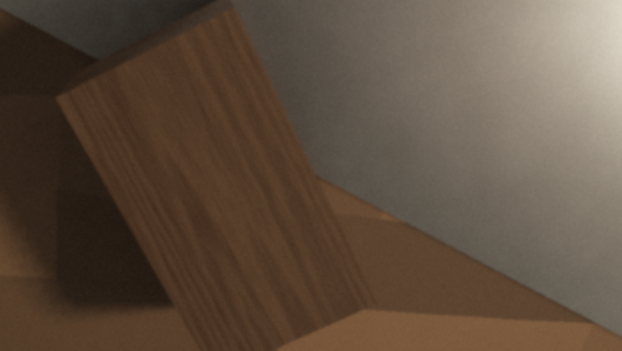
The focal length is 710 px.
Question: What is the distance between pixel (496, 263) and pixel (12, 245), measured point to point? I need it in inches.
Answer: About 5.7 inches

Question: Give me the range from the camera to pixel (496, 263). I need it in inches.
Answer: About 8.9 inches

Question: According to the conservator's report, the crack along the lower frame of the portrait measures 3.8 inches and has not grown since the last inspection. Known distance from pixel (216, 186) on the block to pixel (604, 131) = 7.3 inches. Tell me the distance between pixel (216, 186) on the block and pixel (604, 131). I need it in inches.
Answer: 7.3 inches

